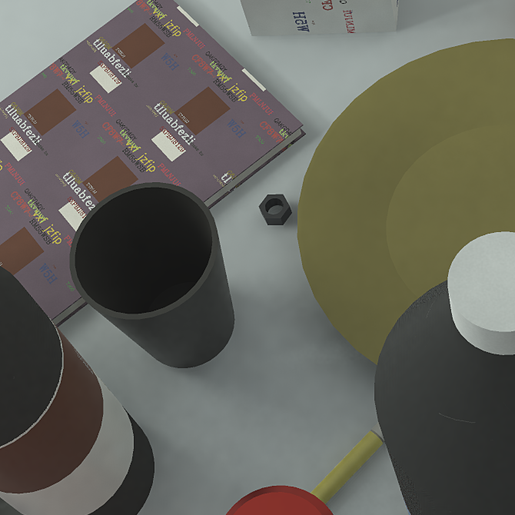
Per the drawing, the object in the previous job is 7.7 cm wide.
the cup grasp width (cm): 7.4
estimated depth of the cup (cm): 69.2
